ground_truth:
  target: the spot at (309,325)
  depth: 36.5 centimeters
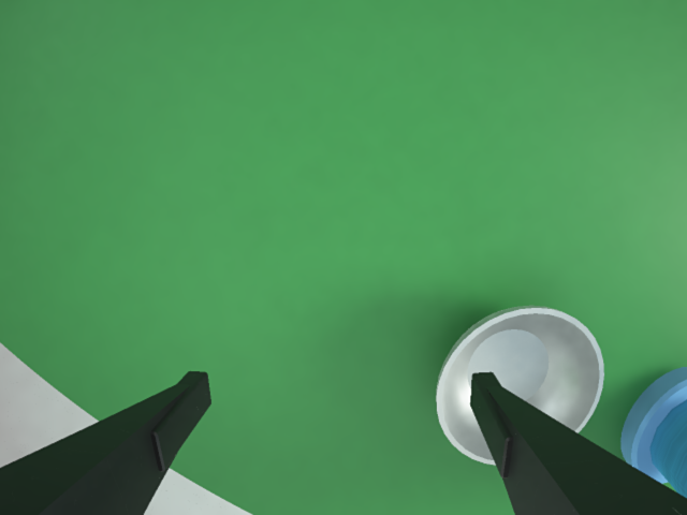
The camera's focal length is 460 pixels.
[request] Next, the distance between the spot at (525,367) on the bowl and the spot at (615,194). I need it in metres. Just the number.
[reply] 0.161
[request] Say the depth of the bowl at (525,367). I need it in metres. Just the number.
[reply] 0.356
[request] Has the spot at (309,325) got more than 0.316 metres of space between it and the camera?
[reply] Yes.
